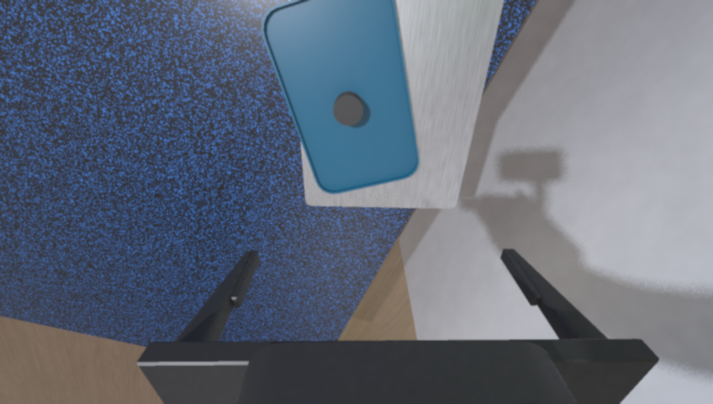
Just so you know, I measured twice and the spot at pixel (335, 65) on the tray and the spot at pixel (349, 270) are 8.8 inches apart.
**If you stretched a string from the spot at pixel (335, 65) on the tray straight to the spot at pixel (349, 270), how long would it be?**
8.8 inches

